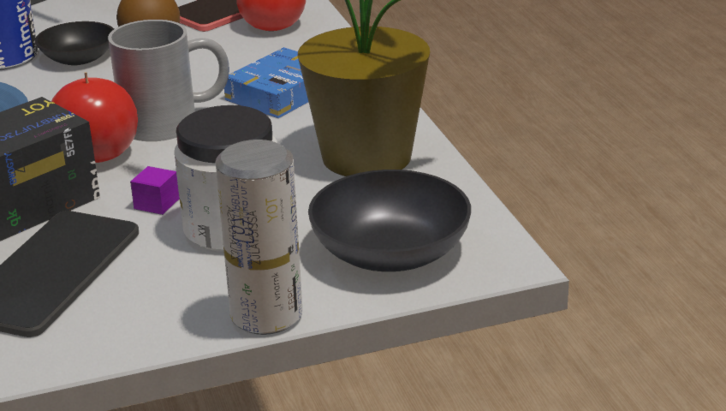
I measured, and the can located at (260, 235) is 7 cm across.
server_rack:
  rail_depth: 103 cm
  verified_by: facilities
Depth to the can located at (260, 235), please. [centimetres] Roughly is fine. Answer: 120 cm.
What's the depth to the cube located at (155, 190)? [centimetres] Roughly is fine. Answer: Depth: 146 cm.
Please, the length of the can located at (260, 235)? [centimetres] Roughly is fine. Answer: 19 cm.
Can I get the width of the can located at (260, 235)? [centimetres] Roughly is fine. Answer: 7 cm wide.
